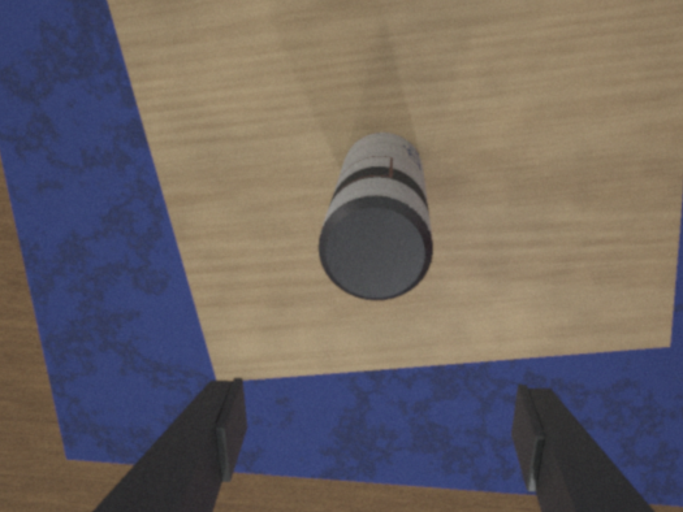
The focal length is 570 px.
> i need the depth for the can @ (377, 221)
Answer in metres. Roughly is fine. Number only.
0.25
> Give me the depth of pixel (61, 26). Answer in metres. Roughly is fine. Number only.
0.36
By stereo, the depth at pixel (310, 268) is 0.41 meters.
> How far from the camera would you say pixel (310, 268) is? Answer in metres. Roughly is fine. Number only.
0.41
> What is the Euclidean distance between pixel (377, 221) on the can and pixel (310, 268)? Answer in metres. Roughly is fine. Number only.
0.17
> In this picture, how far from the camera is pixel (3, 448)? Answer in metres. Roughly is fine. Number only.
1.43
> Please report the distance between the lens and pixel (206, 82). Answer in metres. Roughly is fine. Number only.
0.36
